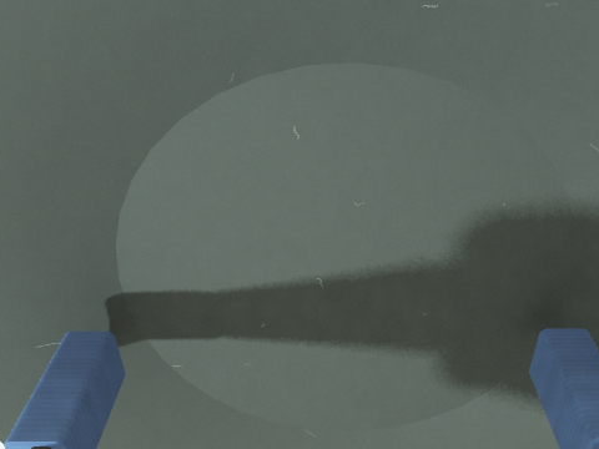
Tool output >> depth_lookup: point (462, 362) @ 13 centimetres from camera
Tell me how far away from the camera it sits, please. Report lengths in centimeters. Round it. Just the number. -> 13
